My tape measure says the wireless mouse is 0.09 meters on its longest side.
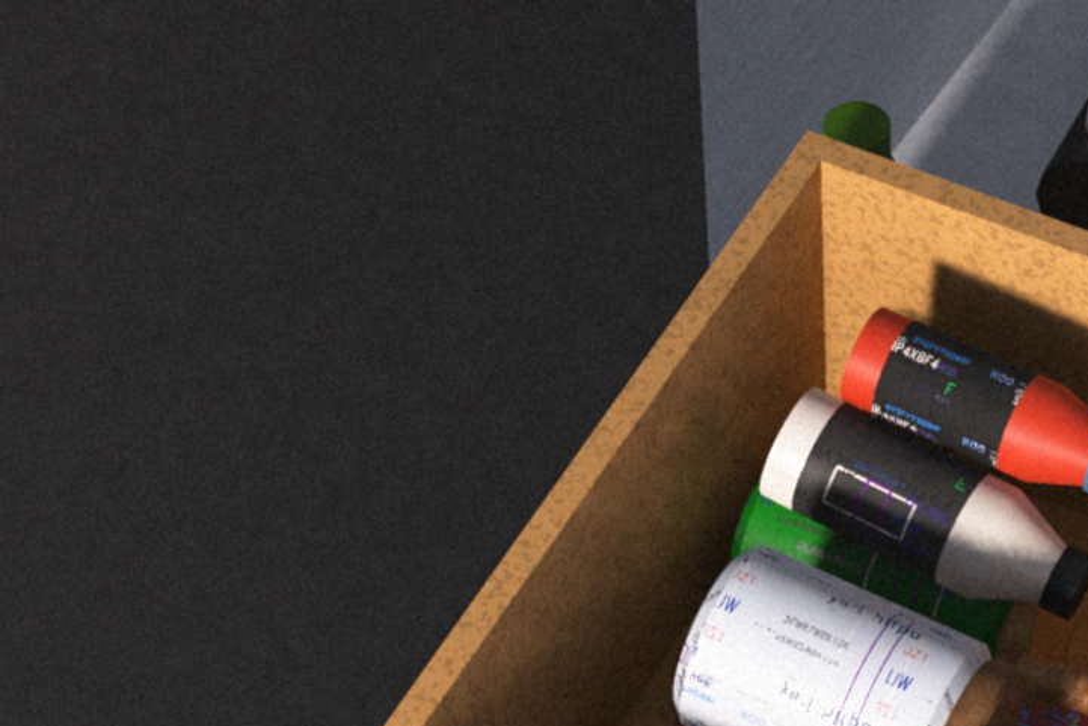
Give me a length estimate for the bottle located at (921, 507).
0.14 meters
